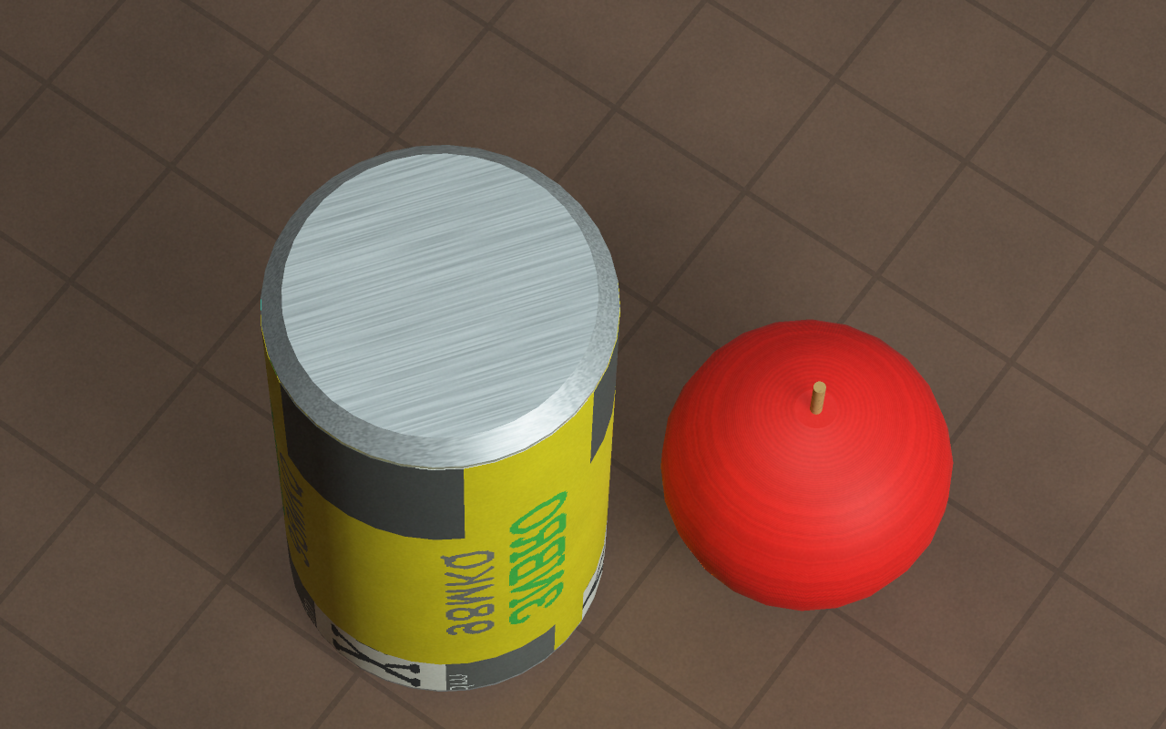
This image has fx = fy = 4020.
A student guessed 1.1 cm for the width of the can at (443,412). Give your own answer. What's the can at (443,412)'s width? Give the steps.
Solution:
Depth ~ 75.5 cm
Endpoints: (272, 418), (613, 418)
Size in pixels = 613 - 272 = 341 px
Real size = depth * size in pixels / focal length = 75.5 * 341 / 4020 = 6.4 cm
